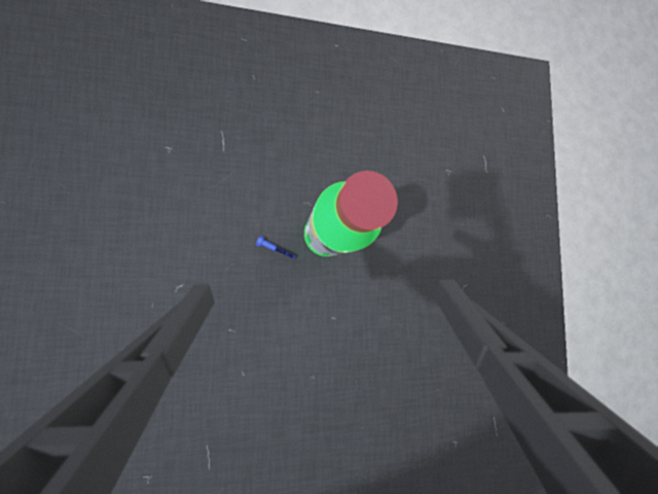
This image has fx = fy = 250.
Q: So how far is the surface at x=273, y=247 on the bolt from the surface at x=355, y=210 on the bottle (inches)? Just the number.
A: 5.3
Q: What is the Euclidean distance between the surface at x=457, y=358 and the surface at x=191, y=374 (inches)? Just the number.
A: 10.4
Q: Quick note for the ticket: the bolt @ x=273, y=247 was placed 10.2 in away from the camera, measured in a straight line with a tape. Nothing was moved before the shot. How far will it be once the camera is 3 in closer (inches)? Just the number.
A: 7.2
